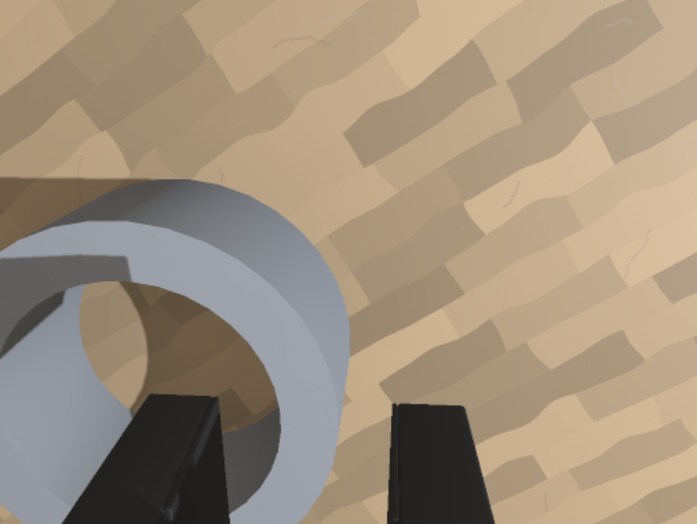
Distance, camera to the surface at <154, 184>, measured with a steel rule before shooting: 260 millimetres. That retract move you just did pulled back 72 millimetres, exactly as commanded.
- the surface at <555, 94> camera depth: 248 millimetres
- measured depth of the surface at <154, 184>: 260 millimetres
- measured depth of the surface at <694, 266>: 266 millimetres
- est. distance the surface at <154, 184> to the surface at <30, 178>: 58 millimetres
